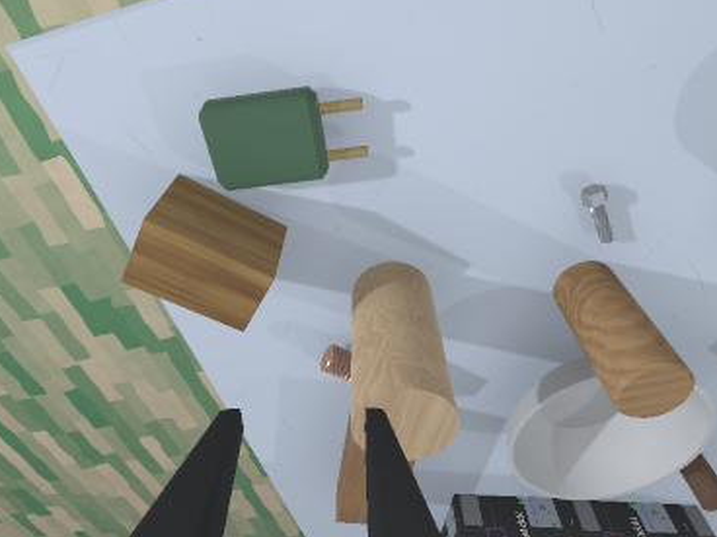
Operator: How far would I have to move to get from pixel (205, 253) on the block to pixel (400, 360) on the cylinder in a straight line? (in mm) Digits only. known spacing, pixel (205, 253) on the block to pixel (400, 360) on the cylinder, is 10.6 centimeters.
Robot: 106
